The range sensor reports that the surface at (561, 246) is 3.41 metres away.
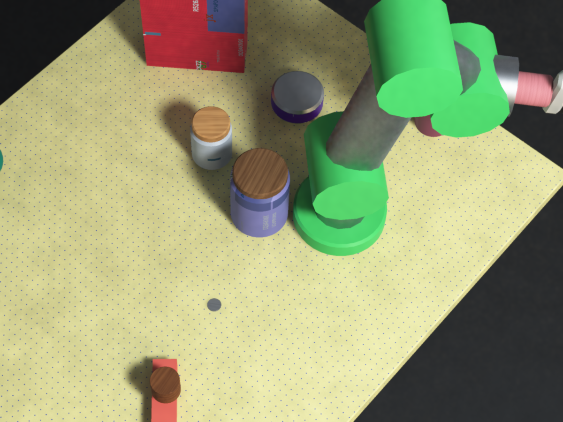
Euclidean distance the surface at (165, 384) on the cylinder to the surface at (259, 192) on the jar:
0.39 metres
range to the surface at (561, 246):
3.41 metres
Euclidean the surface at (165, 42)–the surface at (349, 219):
0.54 metres
